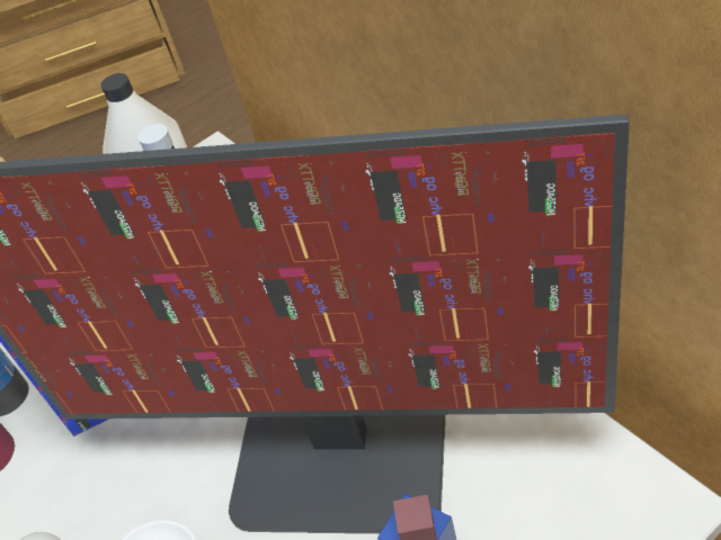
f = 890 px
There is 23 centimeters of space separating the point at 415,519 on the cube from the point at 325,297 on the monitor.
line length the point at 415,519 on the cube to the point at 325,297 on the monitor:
23 centimeters
